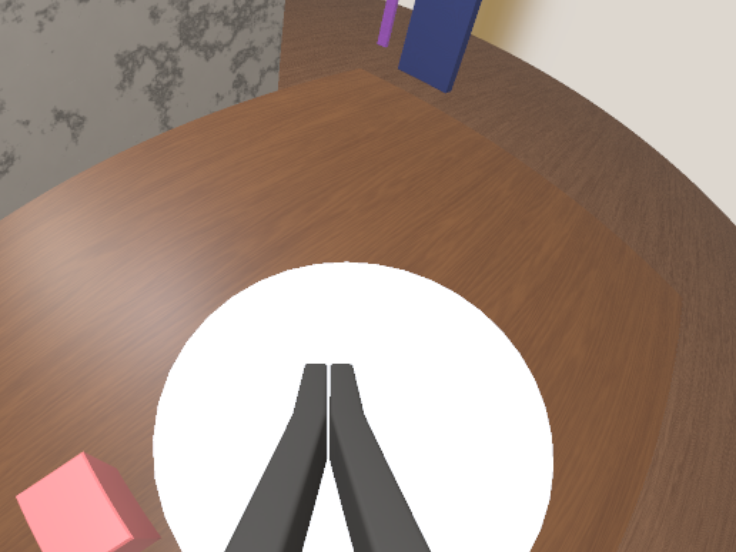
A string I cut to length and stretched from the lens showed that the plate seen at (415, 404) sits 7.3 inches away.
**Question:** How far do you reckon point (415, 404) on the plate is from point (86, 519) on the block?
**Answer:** Straight line: 6.1 inches.

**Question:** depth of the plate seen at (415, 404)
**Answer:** The stated value is 7.3 inches.

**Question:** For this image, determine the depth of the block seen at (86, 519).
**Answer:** It's 3.6 inches away.

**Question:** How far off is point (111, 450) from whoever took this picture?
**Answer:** That's 5.4 inches.

